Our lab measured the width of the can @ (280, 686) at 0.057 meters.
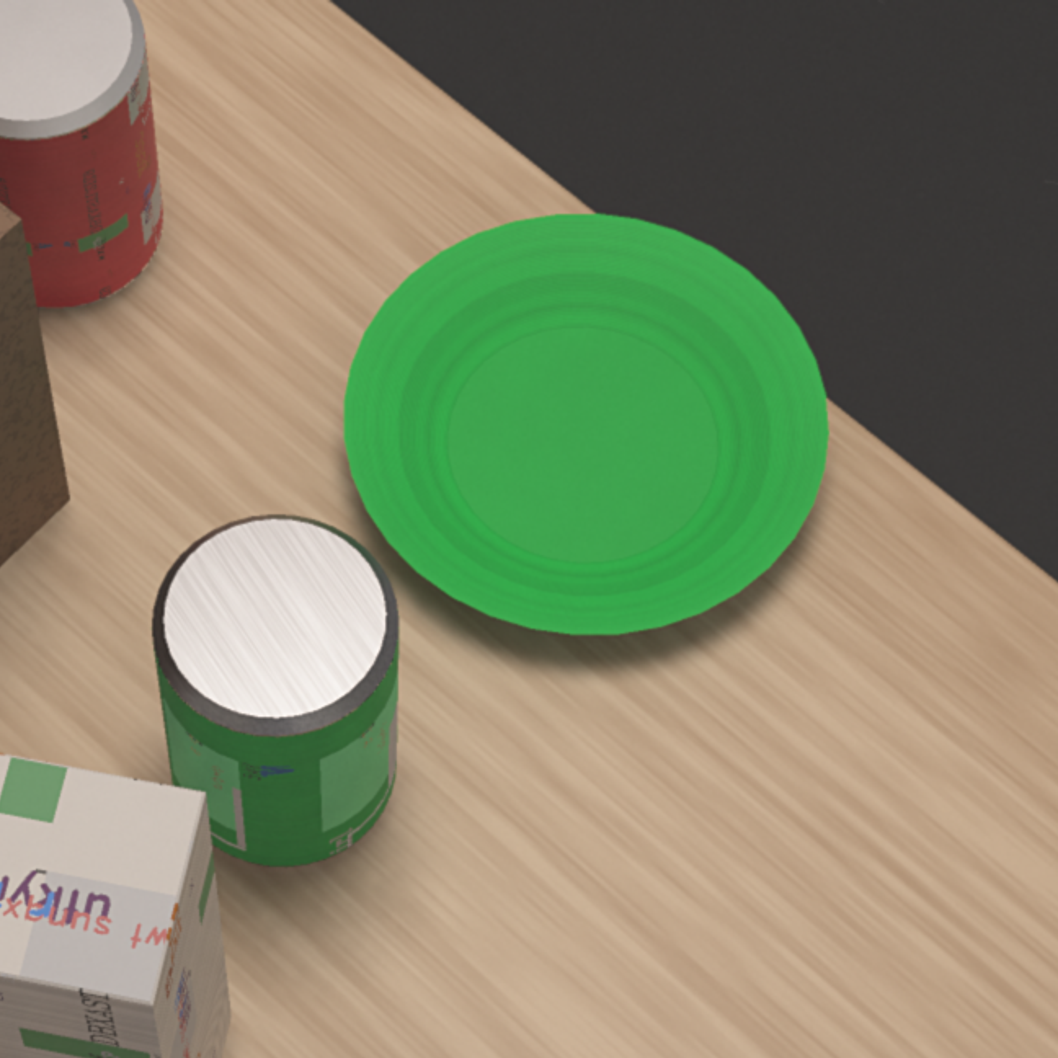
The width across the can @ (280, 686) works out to 0.057 meters.
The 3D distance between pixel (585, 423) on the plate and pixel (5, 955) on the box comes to 0.286 meters.
